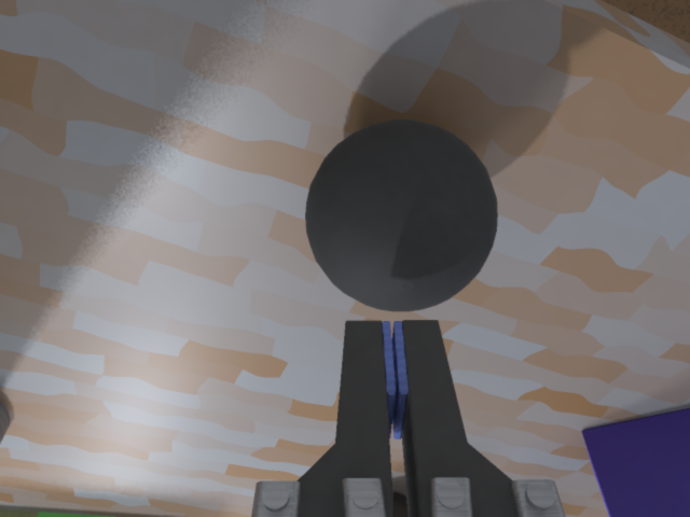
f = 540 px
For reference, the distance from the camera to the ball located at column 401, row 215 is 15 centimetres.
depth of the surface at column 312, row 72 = 18 centimetres
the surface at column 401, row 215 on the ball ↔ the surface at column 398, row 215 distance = 0.1 centimetres
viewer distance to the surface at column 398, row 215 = 15 centimetres
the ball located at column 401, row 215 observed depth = 15 centimetres
